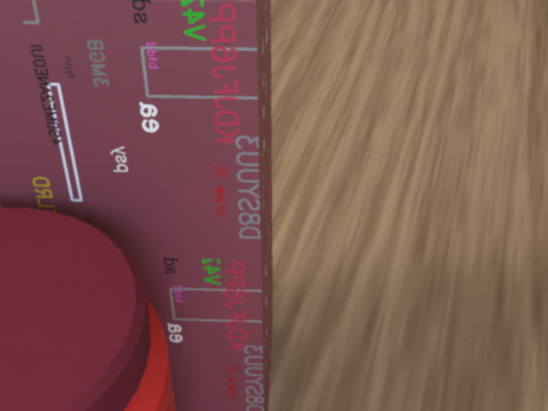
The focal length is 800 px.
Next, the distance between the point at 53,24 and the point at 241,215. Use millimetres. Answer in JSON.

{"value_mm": 68}

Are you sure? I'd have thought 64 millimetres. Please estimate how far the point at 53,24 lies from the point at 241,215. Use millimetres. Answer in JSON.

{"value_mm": 68}

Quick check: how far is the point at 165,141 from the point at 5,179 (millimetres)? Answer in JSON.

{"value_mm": 45}

